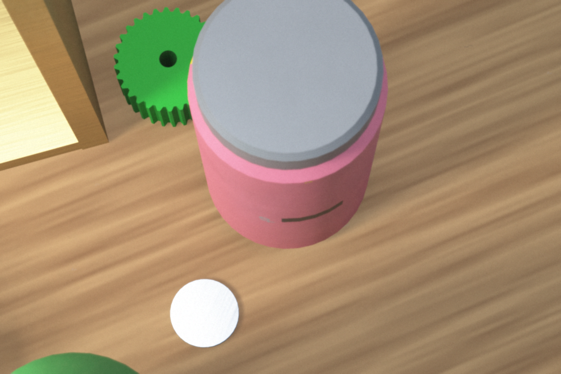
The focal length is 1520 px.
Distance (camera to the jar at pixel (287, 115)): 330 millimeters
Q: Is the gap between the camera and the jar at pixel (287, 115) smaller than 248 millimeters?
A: No.
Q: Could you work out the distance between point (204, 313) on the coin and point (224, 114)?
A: 106 millimeters.
